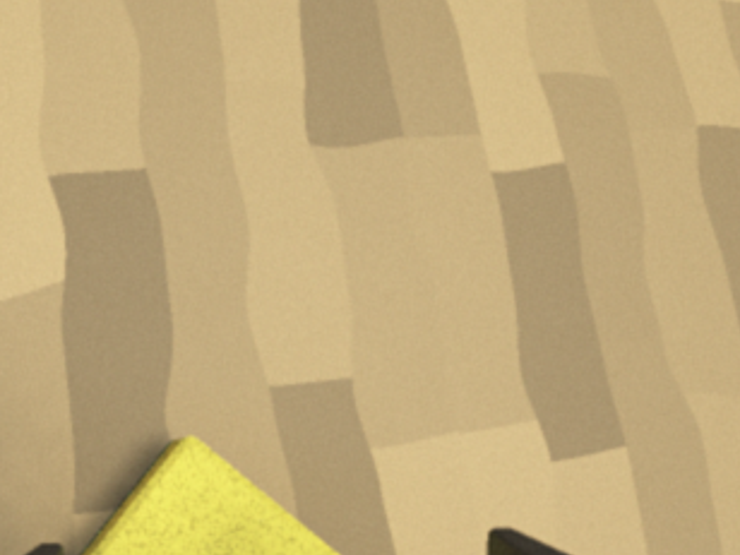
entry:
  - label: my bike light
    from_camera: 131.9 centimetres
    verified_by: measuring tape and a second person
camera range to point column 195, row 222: 21.9 centimetres
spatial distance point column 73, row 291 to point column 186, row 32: 9.4 centimetres
